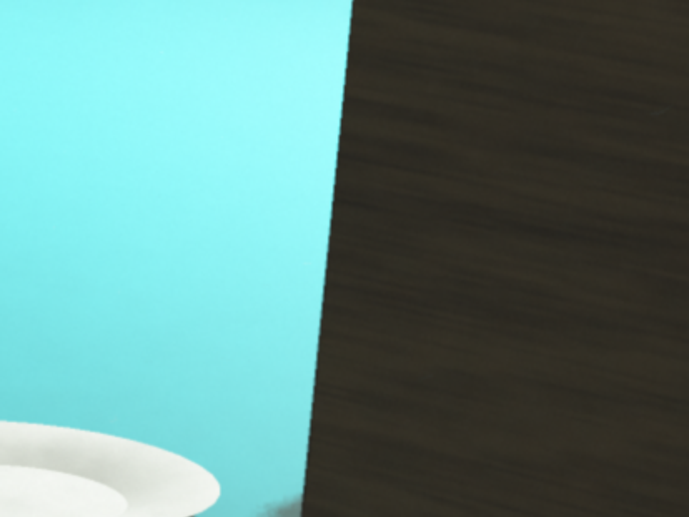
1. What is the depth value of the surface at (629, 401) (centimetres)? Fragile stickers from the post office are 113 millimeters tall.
84.9cm.
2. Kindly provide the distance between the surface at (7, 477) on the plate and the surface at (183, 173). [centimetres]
95.4cm.
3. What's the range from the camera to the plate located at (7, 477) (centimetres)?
149.8cm.
